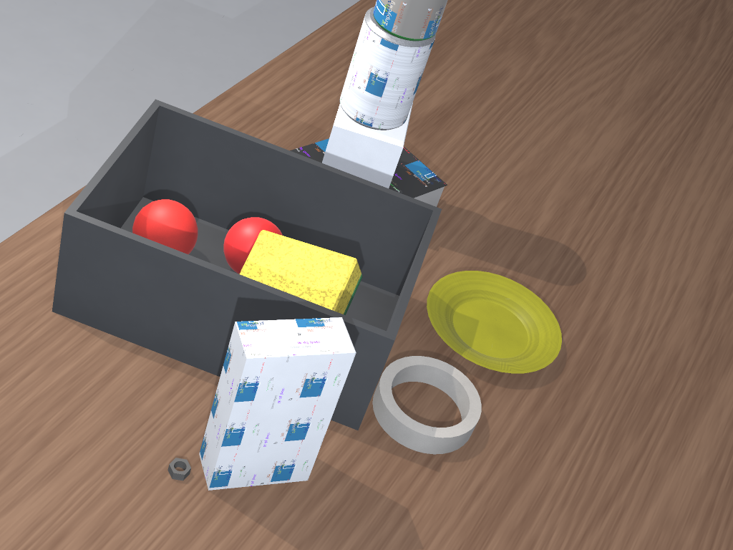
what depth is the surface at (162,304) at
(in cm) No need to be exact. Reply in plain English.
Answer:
102 cm.
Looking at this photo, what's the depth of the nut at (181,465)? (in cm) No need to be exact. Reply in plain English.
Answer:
The depth is 97 cm.
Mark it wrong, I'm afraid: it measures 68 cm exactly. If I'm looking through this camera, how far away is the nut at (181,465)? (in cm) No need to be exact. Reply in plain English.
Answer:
It's 68 cm away.
